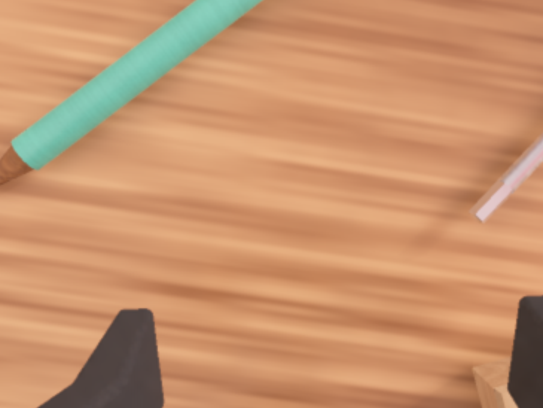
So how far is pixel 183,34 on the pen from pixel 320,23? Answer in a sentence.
That's roughly 3.2 cm.

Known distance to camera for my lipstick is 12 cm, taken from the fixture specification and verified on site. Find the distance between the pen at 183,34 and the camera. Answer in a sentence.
The pen at 183,34 sits about 13.8 cm away.

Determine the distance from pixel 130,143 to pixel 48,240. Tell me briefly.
About 3 cm, straight-line.

